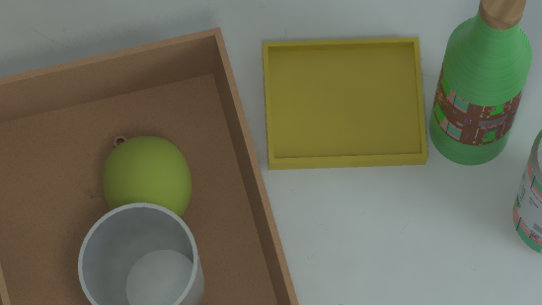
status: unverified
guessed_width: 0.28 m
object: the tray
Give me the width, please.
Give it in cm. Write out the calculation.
Depth ≈ 229.5 cm
Edge pixels: (264, 106), (422, 100)
Span in pixels = √((422 − 264)² + (106 − 100)²) = 158 px
Focal length ≈ 3110 px
True span = depth × span in pixels / focal length = 229.5 × 158 / 3110 = 11.7 cm
